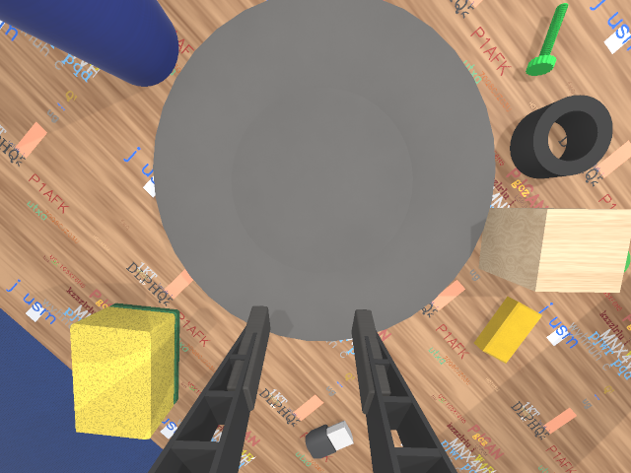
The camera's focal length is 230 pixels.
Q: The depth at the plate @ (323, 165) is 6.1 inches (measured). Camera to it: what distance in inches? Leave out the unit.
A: 6.1
